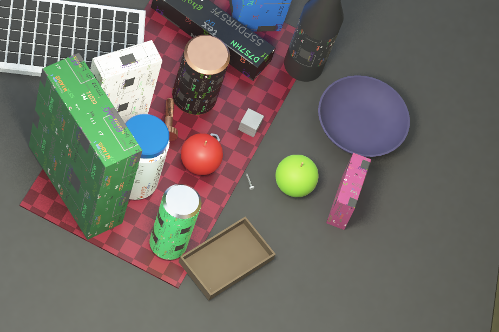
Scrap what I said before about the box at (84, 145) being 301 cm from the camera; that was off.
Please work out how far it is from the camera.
251 cm, roughly.
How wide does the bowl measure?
Around 14 cm, I'd say.
